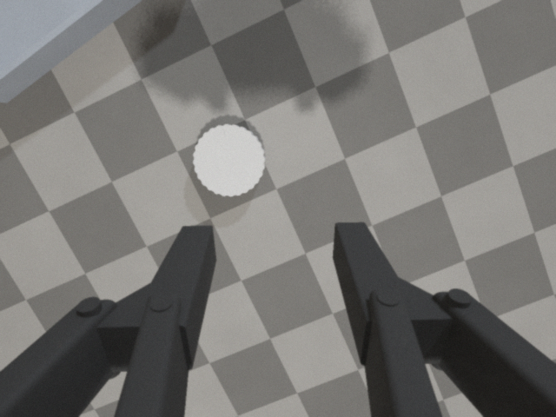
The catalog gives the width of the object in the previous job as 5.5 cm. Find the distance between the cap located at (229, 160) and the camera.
around 19.8 cm
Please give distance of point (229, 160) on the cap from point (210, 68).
around 5.3 cm
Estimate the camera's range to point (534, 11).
around 19.2 cm
